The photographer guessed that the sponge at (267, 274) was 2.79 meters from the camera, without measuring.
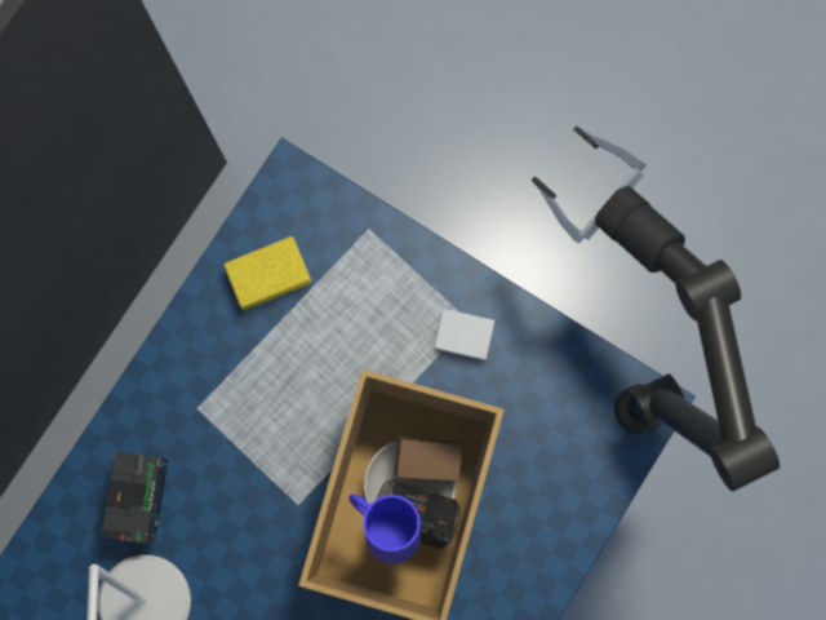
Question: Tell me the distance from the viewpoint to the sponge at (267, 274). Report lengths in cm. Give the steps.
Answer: Actual size ~ 11.1 cm
Endpoints: (234, 287), (302, 259)
Size in pixels = sqrt((302 - 234)**2 + (287 - 259)**2) = 74 px
Focal length ~ 1360 px
Depth = focal length * actual size / size in pixels = 1360 * 11.1 / 74 = 204.0 cm
